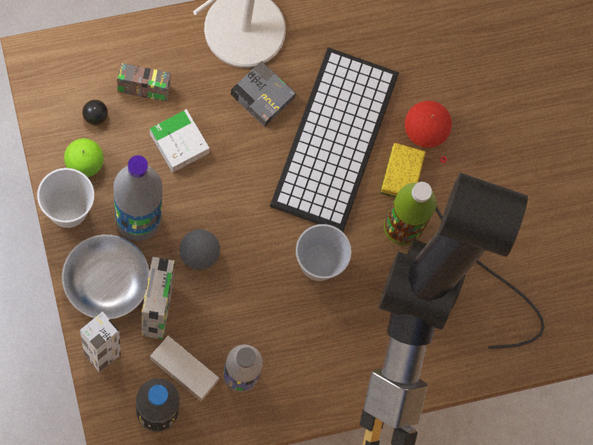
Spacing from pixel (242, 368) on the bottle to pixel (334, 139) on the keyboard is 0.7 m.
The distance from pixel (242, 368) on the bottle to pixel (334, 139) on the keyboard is 0.7 m.
